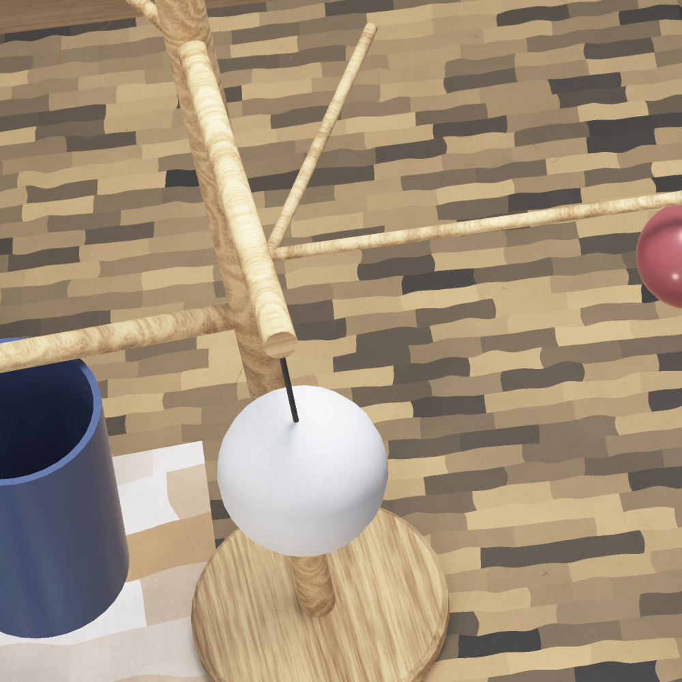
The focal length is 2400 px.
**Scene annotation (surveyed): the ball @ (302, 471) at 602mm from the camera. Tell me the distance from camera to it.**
602mm

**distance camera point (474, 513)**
Around 949mm

